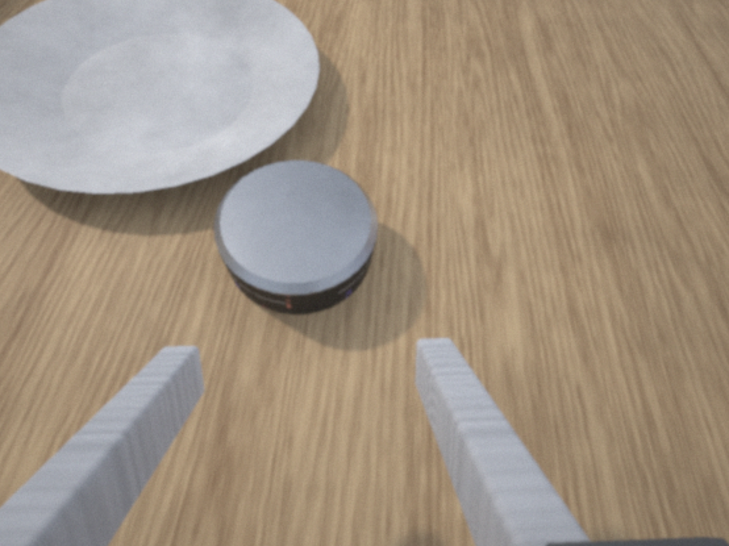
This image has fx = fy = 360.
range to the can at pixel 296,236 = 17.9 cm
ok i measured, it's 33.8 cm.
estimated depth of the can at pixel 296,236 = 33.8 cm
